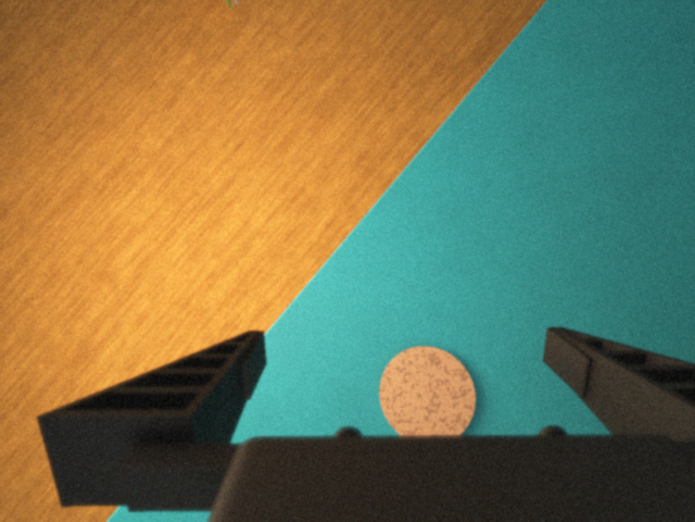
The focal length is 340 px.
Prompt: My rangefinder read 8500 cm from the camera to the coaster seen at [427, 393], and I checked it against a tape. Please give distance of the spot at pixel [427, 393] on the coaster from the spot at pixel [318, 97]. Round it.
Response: approx. 122 cm

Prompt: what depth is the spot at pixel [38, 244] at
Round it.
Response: approx. 133 cm

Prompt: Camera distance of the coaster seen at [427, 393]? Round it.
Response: That 8500 cm doesn't fit this picture. I'd estimate 31 cm.

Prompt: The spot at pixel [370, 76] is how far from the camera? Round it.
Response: approx. 125 cm

